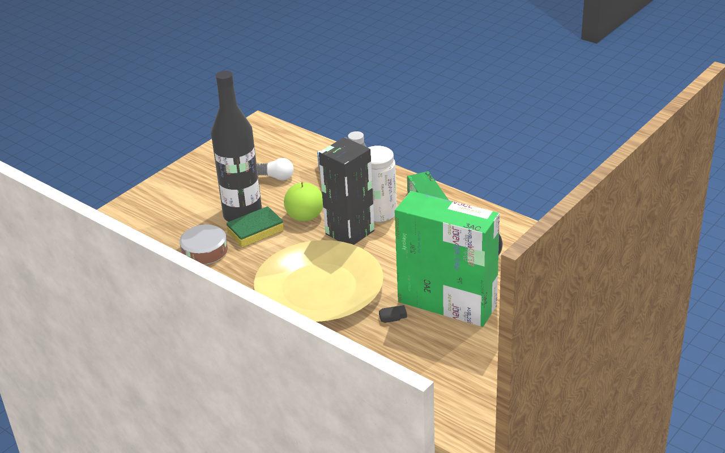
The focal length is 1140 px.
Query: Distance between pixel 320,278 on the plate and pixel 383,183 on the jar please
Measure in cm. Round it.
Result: 22
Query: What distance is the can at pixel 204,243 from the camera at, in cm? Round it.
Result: 206
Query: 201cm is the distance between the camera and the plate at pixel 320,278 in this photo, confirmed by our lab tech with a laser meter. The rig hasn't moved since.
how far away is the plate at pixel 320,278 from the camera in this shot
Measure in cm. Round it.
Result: 201
